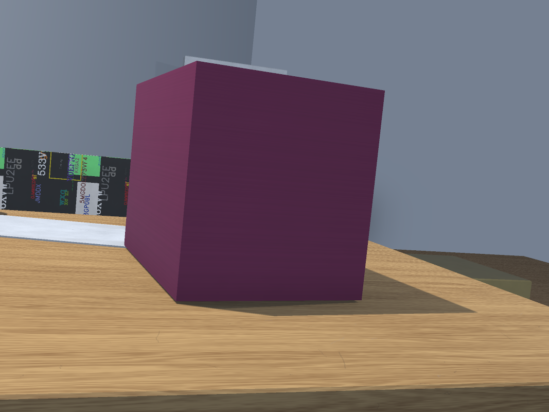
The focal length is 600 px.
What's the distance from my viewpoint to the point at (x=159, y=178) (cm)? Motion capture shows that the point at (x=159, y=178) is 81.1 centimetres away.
81.1 centimetres
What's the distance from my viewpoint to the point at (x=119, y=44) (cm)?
524 centimetres
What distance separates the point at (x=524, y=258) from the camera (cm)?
789.9 centimetres
